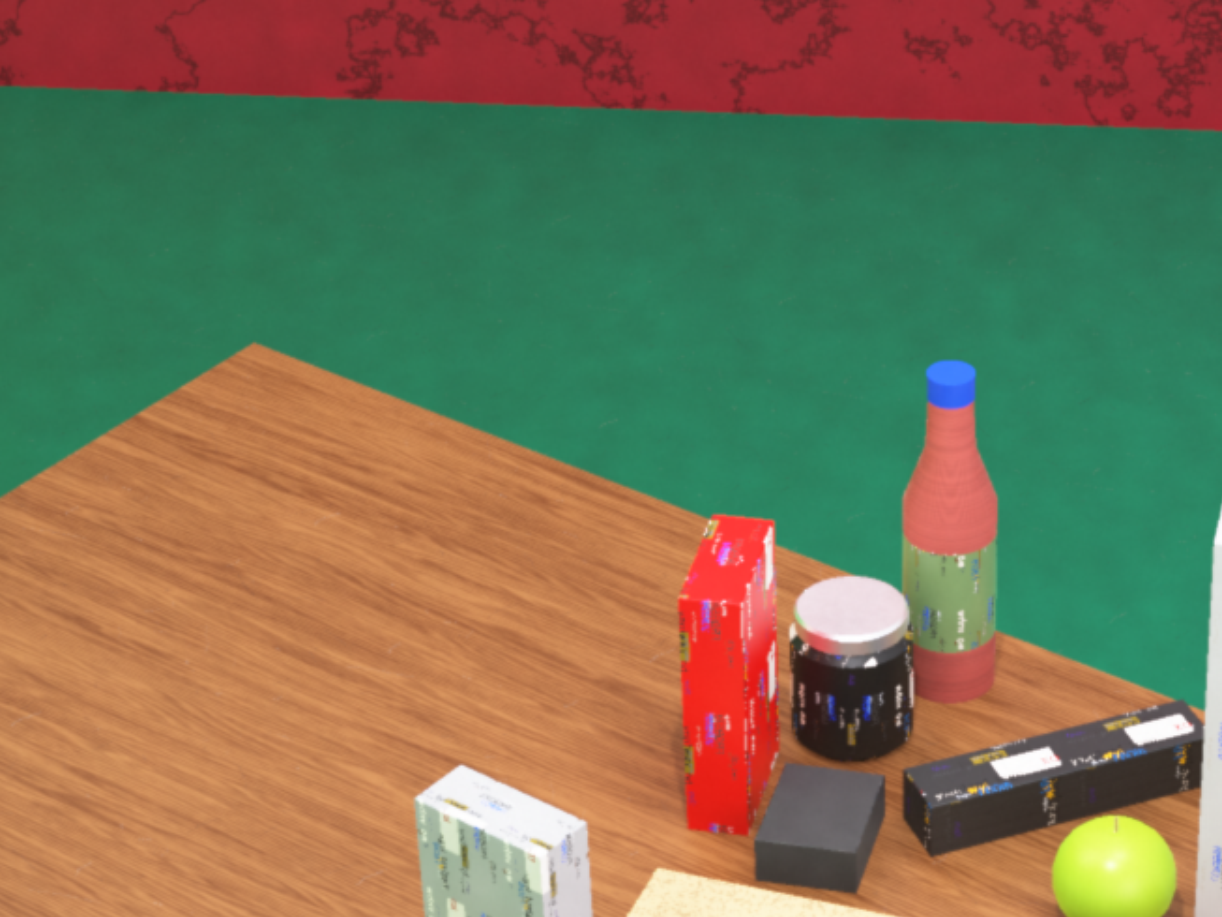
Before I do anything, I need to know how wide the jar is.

8 cm

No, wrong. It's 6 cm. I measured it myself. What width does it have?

6 cm

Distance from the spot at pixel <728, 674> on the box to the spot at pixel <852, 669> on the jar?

9 cm

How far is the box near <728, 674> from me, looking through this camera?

195 cm

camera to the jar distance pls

201 cm

